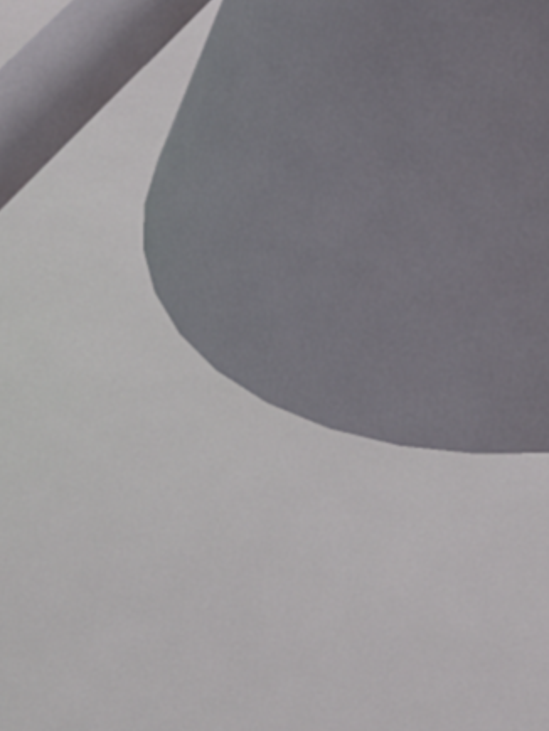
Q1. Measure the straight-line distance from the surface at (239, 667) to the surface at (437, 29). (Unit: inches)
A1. around 8.9 inches

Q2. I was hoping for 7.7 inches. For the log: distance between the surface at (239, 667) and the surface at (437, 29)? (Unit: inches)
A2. around 8.9 inches

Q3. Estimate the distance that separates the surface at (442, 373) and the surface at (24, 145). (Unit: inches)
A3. around 3.8 inches

